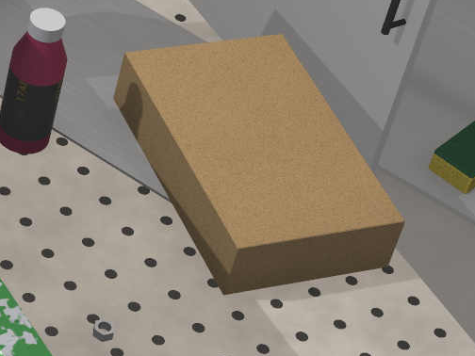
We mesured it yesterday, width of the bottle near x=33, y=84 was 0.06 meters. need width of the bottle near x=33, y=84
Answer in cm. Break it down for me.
Physical size = 6.0 cm (as stated)
Answer: 6.0 cm
